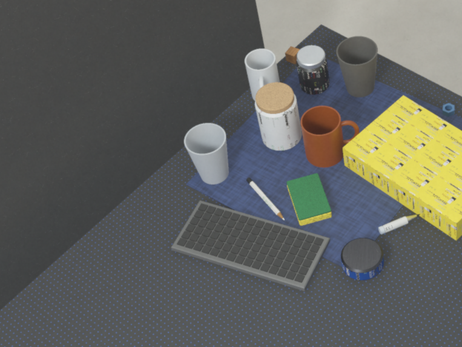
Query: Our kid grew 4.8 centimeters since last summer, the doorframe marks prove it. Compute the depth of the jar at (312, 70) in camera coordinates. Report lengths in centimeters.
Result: 232 centimeters.
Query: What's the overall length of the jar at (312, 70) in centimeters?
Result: 11 centimeters.
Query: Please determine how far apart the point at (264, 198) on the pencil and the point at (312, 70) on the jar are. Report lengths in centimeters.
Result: 32 centimeters.
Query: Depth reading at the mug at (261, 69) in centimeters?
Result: 230 centimeters.
